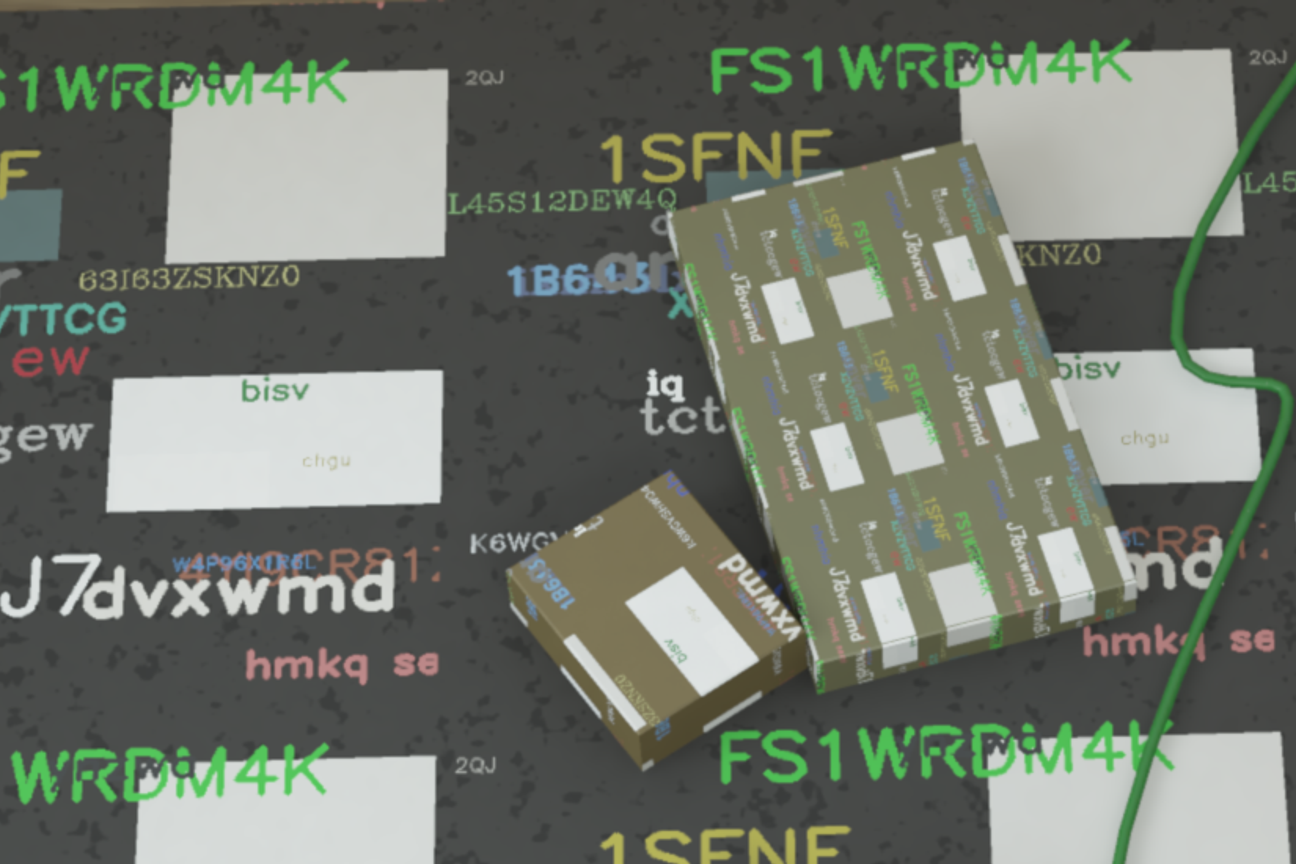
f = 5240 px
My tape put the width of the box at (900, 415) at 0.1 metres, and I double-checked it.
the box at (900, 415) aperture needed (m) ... 0.1
